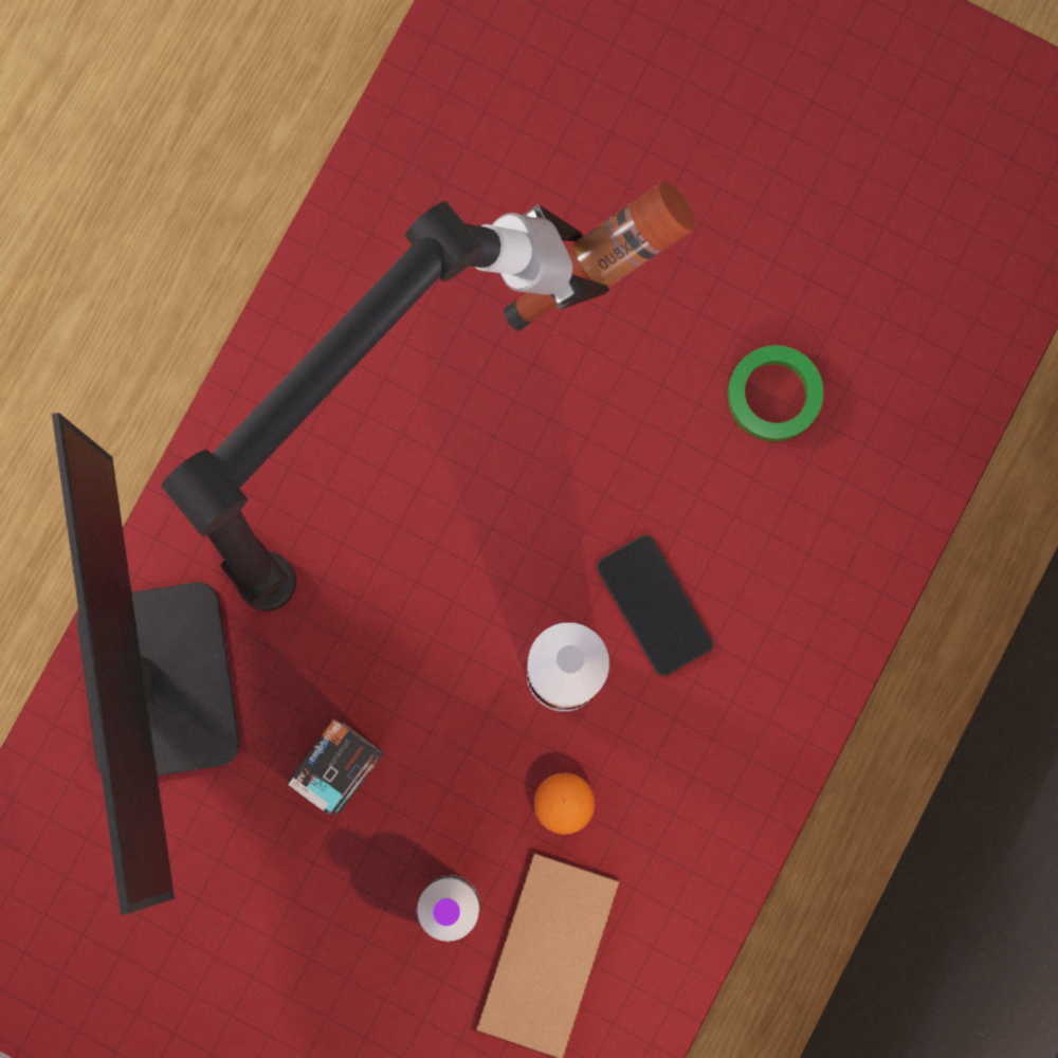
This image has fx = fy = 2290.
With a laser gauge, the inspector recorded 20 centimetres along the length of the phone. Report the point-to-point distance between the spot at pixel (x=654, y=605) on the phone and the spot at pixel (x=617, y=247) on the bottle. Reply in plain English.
Straight line: 65 centimetres.
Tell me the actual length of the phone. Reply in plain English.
Based on your figure, 20 centimetres.
